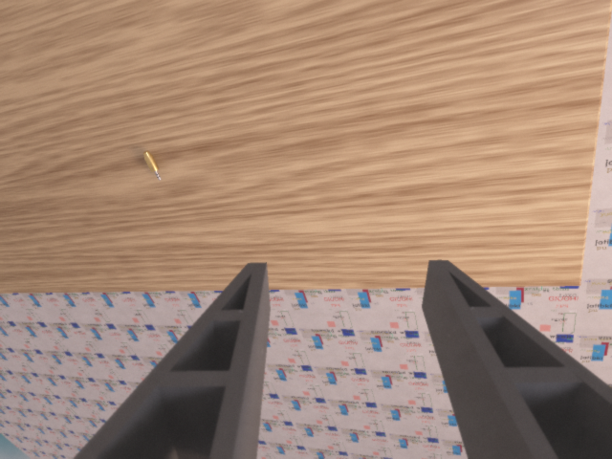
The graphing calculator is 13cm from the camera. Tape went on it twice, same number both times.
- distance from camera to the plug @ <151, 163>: 50cm
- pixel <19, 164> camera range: 57cm
